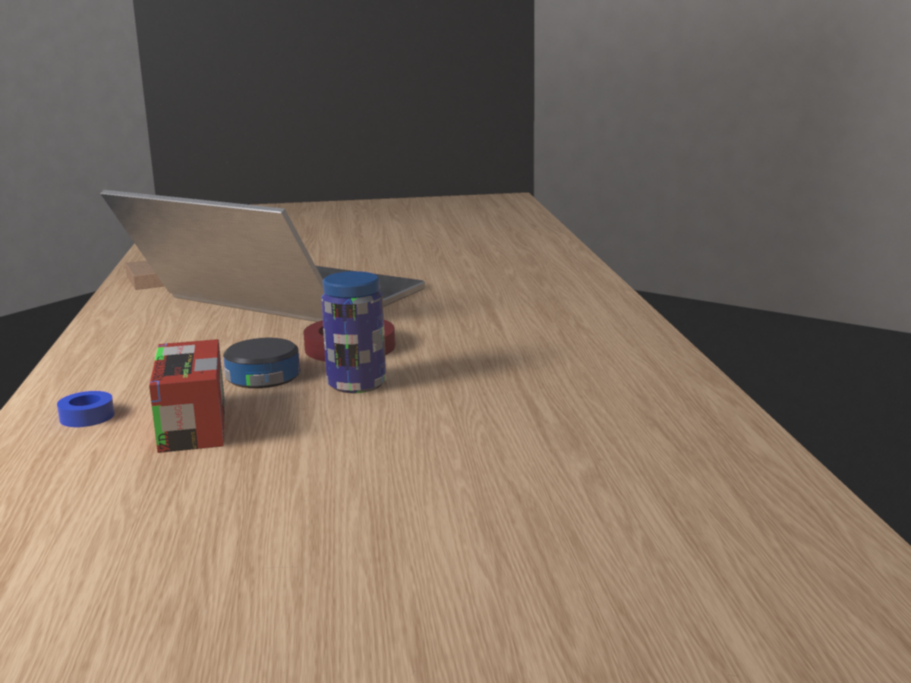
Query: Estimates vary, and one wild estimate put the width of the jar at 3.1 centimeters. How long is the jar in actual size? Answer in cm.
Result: About 13.1 centimeters.
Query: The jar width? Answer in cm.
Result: About 6.5 centimeters.
